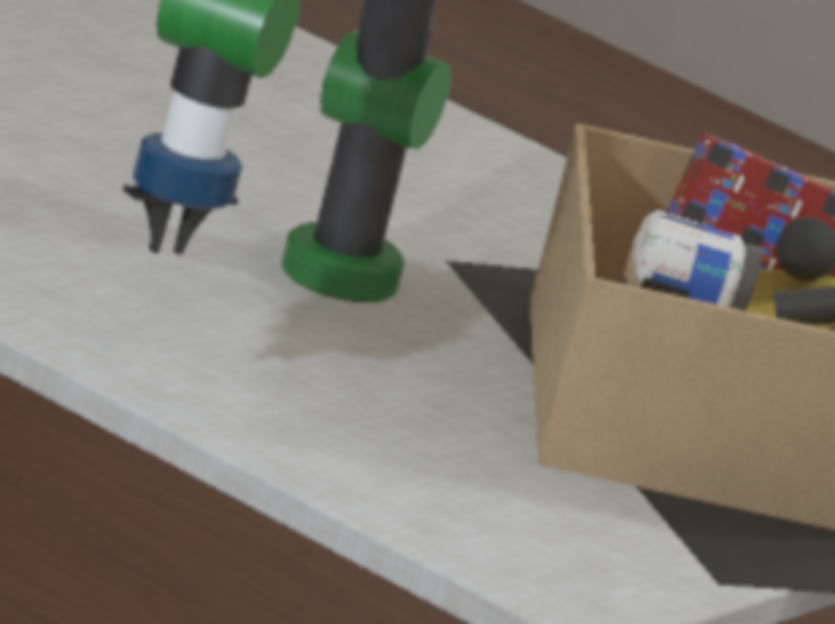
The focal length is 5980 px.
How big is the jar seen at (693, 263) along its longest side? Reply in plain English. Somewhere around 0.11 m.
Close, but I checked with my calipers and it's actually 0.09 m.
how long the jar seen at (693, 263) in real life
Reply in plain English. The answer is 0.09 m.
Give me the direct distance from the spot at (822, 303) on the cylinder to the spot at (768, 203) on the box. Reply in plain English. 0.17 m
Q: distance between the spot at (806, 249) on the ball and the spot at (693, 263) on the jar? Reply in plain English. I get 0.13 m.
